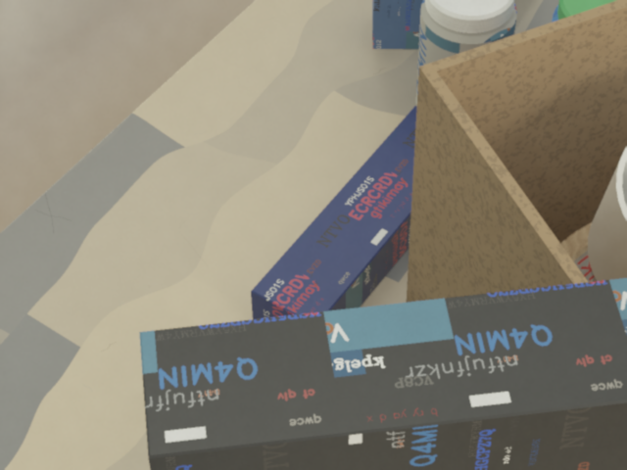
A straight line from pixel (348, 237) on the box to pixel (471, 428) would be 402 millimeters long.
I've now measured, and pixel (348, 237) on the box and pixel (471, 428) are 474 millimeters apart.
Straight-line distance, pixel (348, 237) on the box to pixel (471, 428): 474 millimeters.
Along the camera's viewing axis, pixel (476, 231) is 936 millimeters out.
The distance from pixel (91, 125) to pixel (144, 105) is 164 millimeters.
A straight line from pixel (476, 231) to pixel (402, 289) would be 224 millimeters long.
